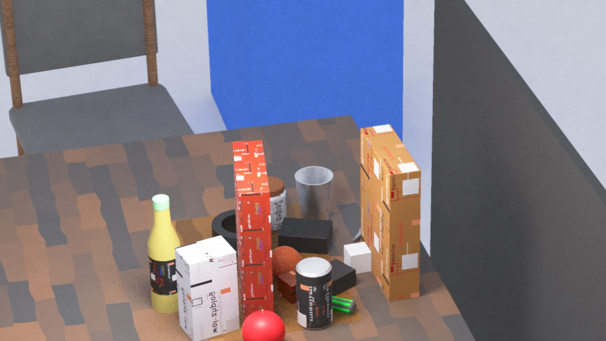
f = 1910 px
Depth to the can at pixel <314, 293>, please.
349 centimeters
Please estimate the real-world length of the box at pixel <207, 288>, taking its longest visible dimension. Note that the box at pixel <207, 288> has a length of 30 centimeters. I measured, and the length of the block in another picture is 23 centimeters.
30 centimeters
